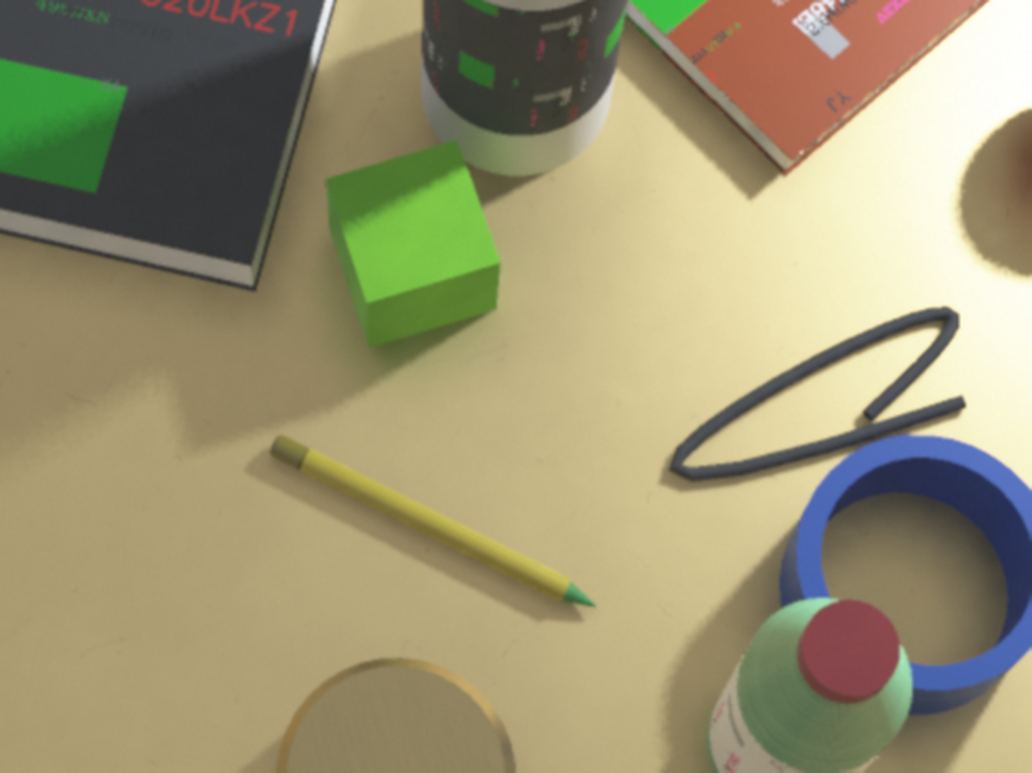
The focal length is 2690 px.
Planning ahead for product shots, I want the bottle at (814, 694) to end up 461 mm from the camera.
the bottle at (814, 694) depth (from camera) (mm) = 841
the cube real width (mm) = 56
